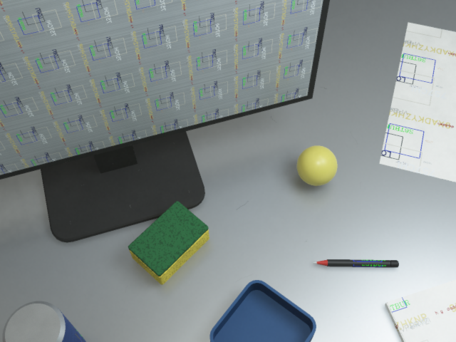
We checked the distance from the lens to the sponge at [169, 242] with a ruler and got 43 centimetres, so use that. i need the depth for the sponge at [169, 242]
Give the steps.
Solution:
Depth = 43.0 cm (from the question)
No estimate is needed, so the answer is 43.0 cm.
